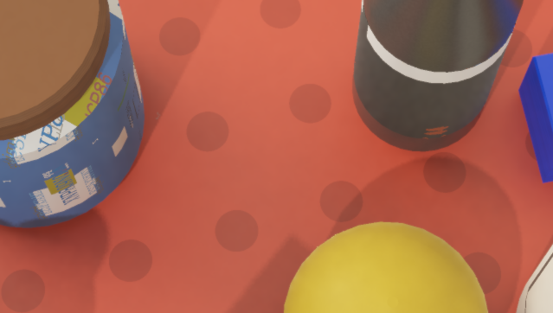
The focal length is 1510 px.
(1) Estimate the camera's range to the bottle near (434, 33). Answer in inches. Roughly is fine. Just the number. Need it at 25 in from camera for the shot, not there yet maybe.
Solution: 18
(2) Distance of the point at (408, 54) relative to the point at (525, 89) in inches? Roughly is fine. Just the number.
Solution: 4
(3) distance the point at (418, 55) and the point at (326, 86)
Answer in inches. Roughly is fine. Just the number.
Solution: 4
